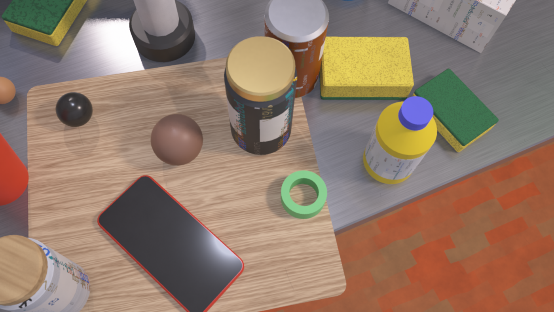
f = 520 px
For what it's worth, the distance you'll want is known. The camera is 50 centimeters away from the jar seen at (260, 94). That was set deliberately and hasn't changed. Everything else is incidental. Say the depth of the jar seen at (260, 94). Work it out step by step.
Distance ≈ 50.0 cm, as given
So the depth is 50.0 cm.
